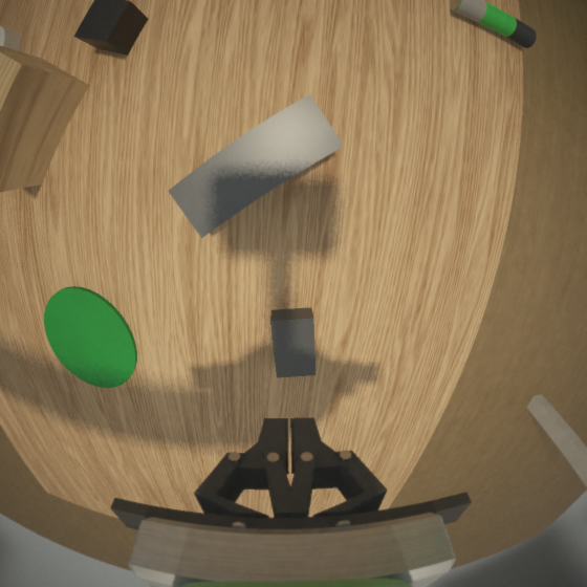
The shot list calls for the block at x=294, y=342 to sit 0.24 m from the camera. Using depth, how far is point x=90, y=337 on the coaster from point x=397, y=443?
0.292 m or so.
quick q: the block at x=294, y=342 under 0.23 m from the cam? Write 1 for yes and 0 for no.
1
